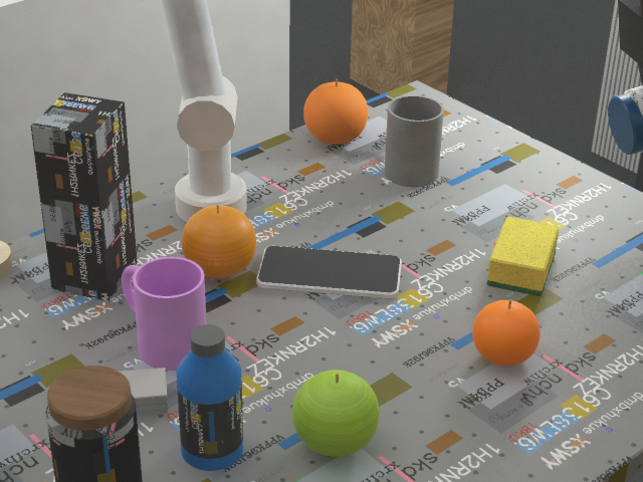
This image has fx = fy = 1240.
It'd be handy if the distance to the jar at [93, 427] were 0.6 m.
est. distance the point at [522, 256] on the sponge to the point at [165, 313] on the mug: 0.41 m.
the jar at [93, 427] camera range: 0.98 m.
